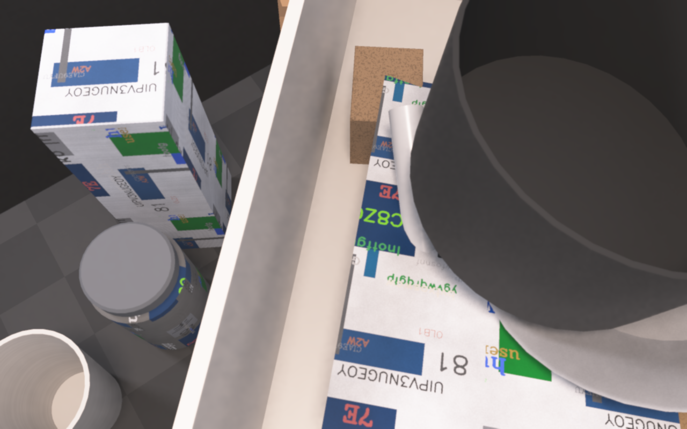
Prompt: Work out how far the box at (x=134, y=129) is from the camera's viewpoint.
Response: About 34.8 centimetres.

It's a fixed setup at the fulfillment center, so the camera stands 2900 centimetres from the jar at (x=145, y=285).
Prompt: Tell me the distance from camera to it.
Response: Roughly 39.4 centimetres. The 2900 centimetres figure must have the wrong number or unit.

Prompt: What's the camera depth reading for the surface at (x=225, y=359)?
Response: 31.6 centimetres from the camera.

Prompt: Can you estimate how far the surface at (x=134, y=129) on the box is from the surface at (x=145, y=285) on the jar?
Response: It comes to 10.5 centimetres.

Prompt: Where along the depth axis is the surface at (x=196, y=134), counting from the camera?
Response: Somewhere near 42.4 centimetres.

